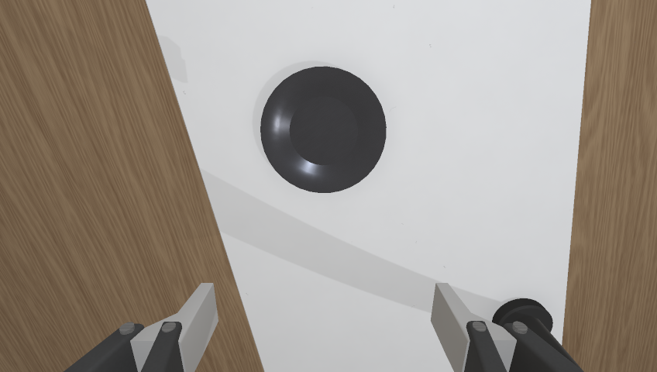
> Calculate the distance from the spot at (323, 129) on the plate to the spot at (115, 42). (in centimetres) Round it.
114
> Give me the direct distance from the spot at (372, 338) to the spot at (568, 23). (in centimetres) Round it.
54
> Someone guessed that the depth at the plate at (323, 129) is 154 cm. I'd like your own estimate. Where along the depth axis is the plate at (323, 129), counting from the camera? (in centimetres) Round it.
42
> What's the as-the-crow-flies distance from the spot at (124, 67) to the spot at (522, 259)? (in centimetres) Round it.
139
